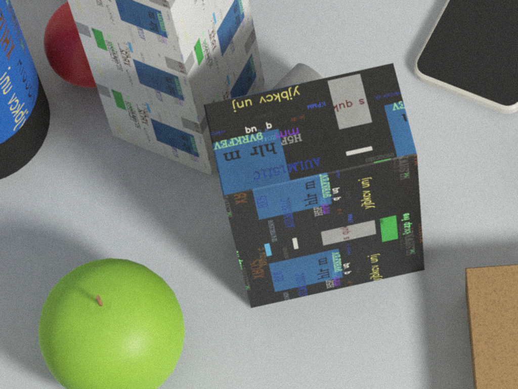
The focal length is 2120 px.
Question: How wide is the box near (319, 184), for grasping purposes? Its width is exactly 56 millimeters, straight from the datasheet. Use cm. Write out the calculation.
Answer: Physical size = 5.6 cm (from the question)
So the width is 5.6 cm.
